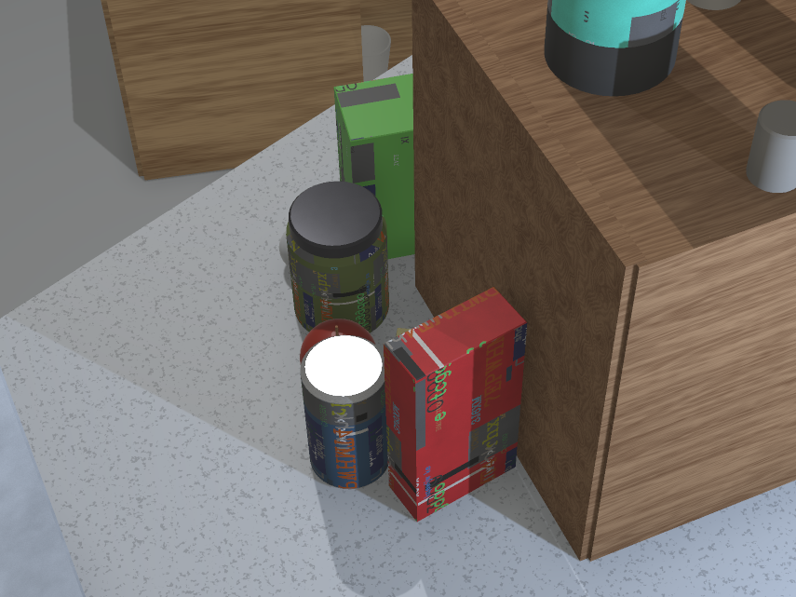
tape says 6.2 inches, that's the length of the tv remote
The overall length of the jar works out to 4.5 inches.
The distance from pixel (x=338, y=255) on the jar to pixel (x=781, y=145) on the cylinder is 16.5 inches.
